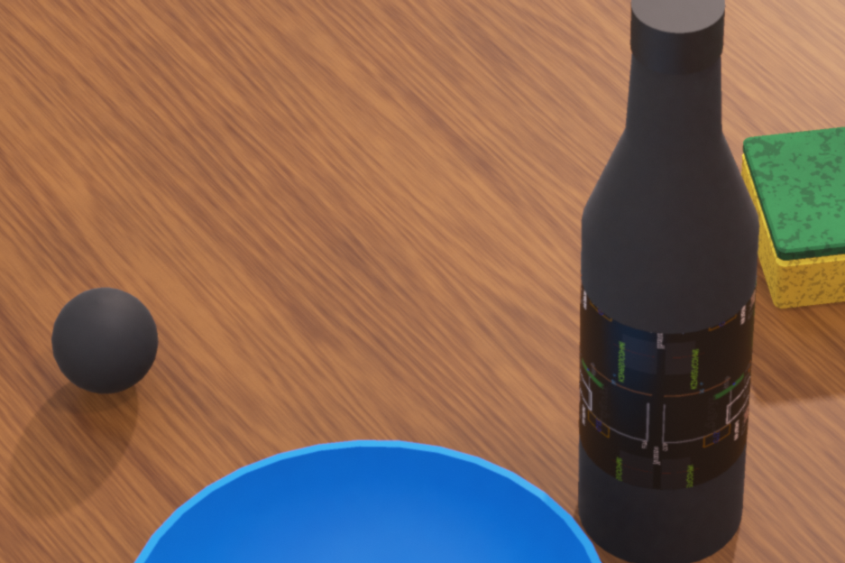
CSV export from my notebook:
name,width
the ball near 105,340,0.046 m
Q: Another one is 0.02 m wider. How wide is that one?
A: 0.066 m.
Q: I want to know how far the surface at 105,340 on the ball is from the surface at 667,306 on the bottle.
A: 0.281 m.
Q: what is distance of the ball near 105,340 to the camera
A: 1.502 m.
